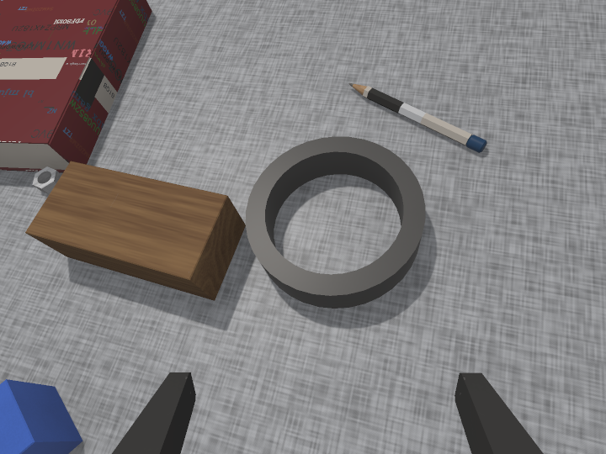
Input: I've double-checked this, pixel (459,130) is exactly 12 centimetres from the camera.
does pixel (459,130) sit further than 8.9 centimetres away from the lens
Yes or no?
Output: Yes.
